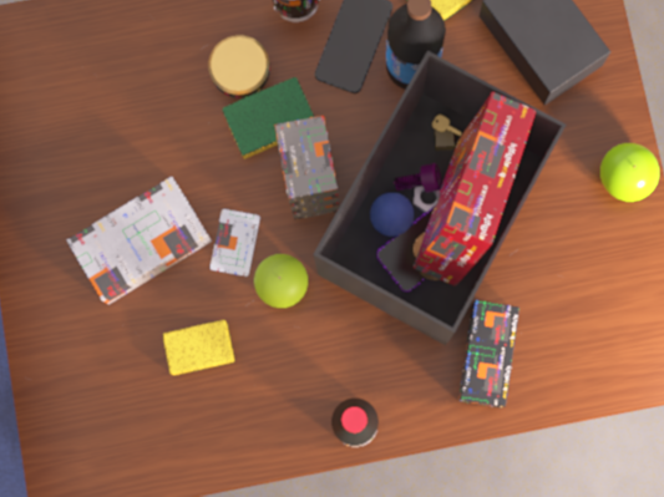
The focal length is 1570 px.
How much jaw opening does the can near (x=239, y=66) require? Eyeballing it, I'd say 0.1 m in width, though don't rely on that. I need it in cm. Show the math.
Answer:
Distance from the camera ≈ 219.9 cm
Edge pixels: (218, 88), (261, 45)
Span in the image = √((261 − 218)² + (88 − 45)²) = 61 px
Physical span = distance from the camera × span in the image / focal length = 219.9 × 61 / 1570 = 8.5 cm
